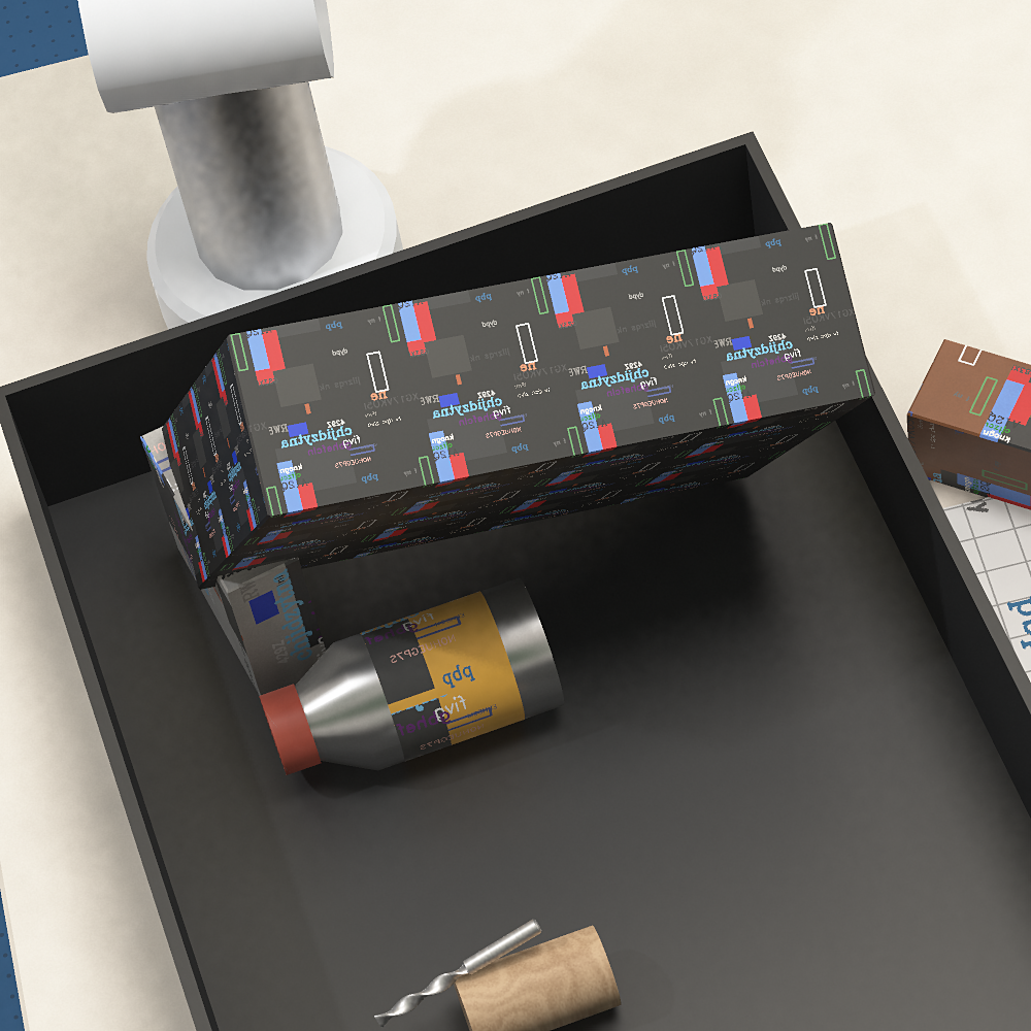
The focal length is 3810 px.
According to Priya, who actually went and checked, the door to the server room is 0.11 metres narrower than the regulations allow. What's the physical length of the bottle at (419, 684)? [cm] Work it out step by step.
Depth ≈ 134.2 cm
Edge pixels: (272, 735), (545, 640)
Apparent size = √((545 - 272)² + (735 - 640)²) = 289 px
True size = depth × apparent size / focal length = 134.2 × 289 / 3810 = 10.2 cm
